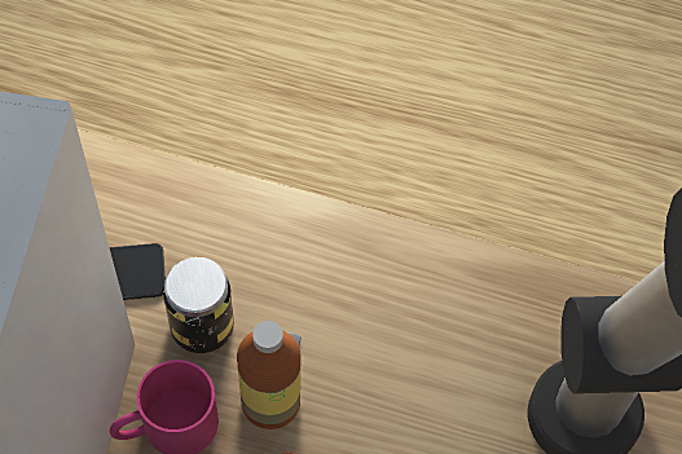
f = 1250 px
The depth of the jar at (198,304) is 1.34 m.
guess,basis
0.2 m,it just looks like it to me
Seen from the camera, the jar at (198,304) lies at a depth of 1.34 m.
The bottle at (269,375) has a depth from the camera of 1.27 m.
